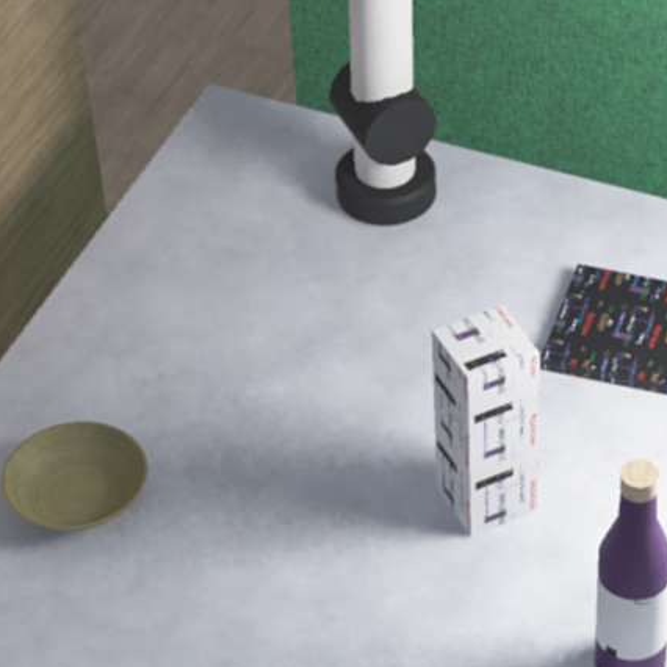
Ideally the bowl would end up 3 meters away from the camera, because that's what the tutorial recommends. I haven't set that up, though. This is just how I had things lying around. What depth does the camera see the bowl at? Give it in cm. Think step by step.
True size: about 12.6 cm
Edges: (2, 475), (146, 475)
Size in pixels = 146 - 2 = 144 px
Focal length: about 2580 px
Depth = focal length * true size / size in pixels = 2580 * 12.6 / 144 = 225.8 cm
